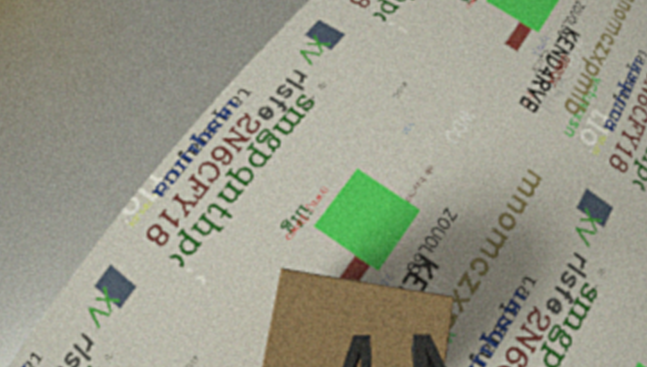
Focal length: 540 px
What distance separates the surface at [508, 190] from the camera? 27.3 centimeters
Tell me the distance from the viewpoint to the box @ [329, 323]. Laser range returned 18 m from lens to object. About 18 centimeters, going by the photo. Is 18 m a typo?
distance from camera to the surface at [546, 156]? 28 centimeters
